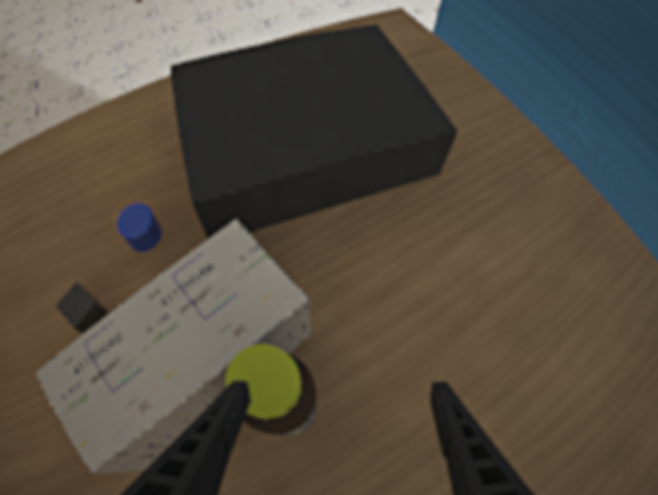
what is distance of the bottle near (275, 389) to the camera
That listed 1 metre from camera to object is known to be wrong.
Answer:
around 0.158 metres
